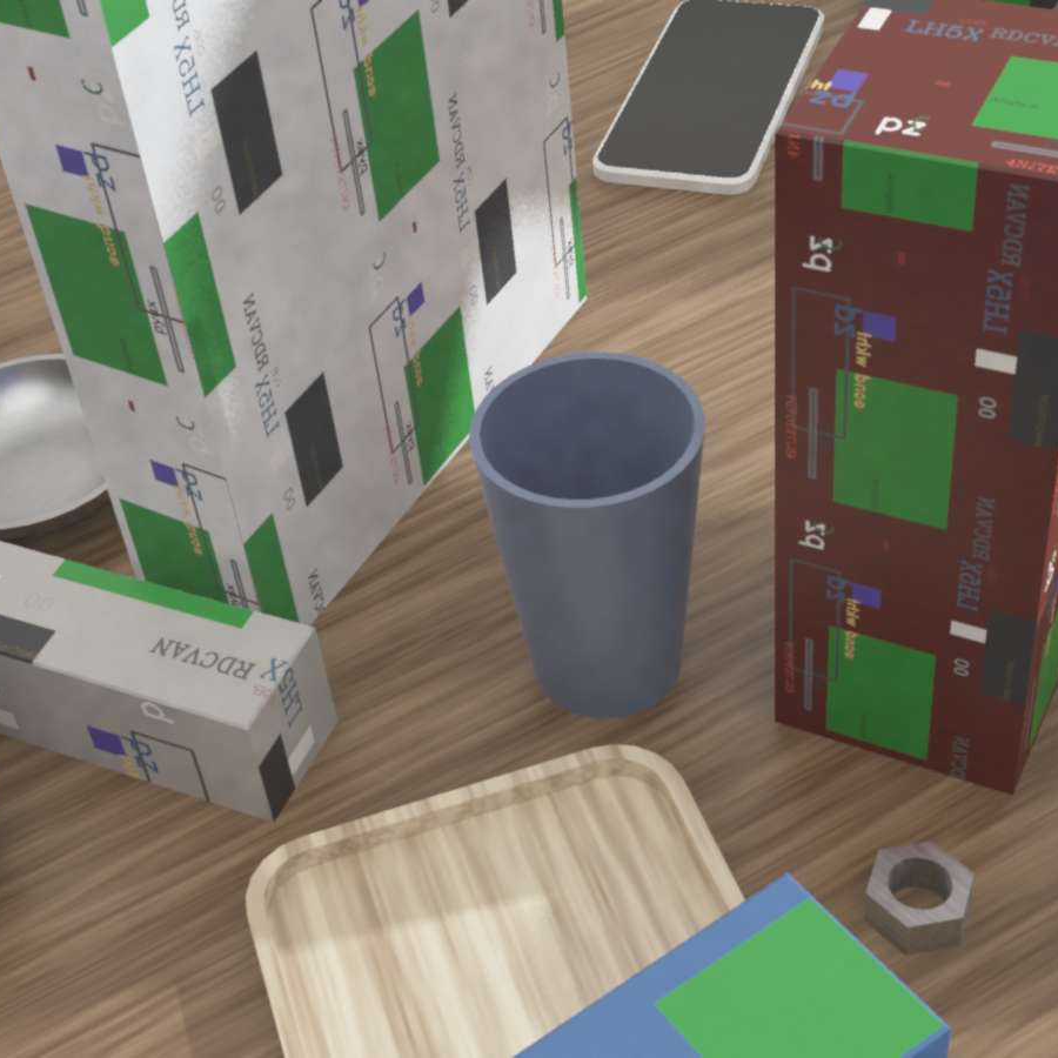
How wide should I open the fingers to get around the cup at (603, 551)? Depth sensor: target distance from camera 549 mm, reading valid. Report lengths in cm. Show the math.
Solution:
Depth ≈ 54.9 cm (from the question)
Opposite edges: (492, 523), (693, 544)
Size in pixels = √((693 - 492)² + (544 - 523)²) = 202 px
Focal length ≈ 1930 px
Physical size = depth · size in pixels / focal length = 54.9 · 202 / 1930 = 5.7 cm
